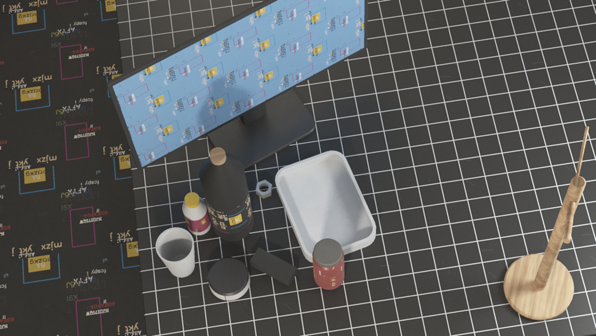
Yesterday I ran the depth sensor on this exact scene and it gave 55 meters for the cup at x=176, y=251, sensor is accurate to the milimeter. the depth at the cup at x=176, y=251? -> 55 meters can't be right. It looks like about 2.43 meters.
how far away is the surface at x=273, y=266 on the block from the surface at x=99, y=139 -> 1.32 meters
